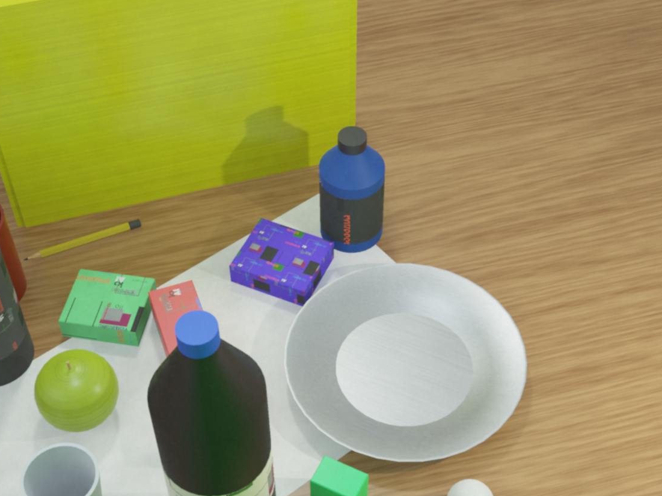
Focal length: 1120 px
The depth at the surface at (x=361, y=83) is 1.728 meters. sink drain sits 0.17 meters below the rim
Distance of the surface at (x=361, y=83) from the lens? 1.728 meters
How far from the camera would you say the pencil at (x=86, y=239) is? 1.507 meters
